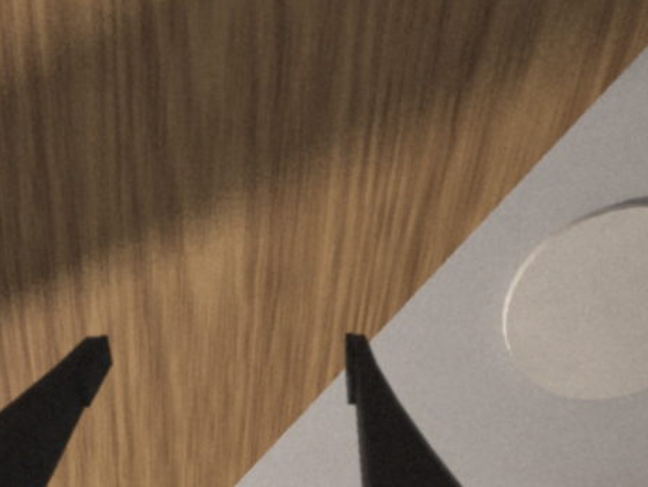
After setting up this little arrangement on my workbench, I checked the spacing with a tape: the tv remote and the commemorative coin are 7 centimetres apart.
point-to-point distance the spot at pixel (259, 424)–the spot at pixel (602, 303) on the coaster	15 centimetres
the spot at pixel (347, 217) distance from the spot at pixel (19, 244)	12 centimetres
